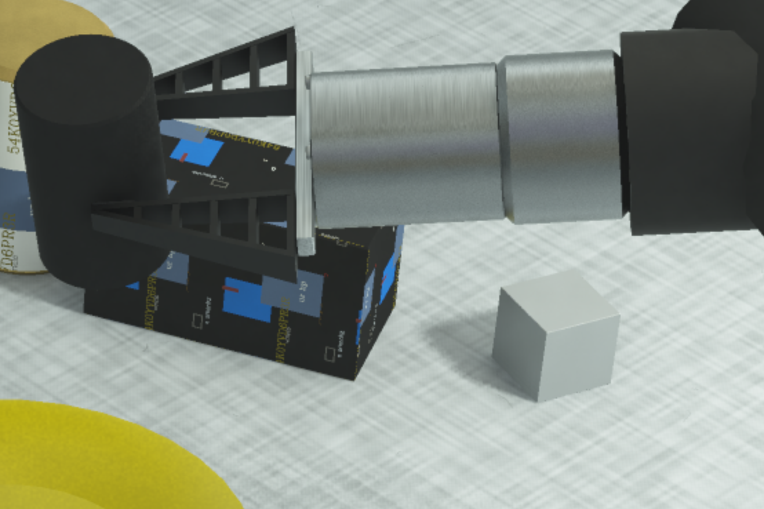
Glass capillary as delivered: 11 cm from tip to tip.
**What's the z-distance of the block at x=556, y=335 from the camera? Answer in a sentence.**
Along the camera's viewing axis, the block at x=556, y=335 is 206 cm out.

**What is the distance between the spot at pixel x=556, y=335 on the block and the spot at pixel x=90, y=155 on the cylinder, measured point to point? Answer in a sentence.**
The vector from the spot at pixel x=556, y=335 on the block to the spot at pixel x=90, y=155 on the cylinder has a length of 58 cm.

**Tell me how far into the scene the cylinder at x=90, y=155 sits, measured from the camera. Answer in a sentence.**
Seen from the camera, the cylinder at x=90, y=155 lies at a depth of 154 cm.

